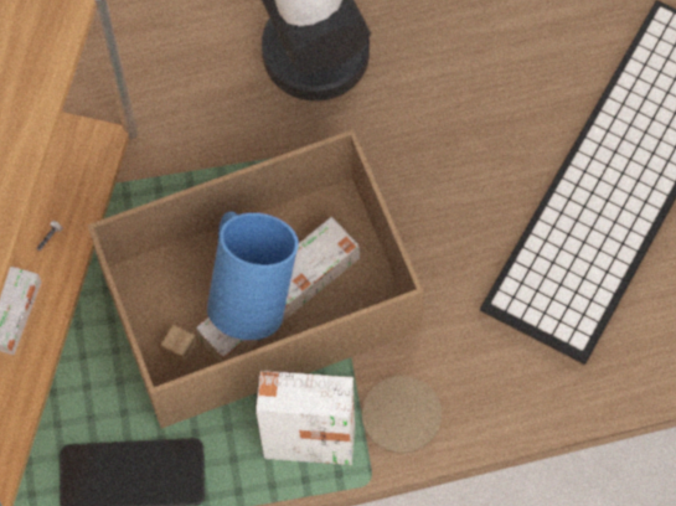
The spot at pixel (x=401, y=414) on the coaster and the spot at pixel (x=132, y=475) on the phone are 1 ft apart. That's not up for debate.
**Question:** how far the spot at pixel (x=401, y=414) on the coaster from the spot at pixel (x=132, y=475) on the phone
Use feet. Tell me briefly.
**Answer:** I get 1 ft.

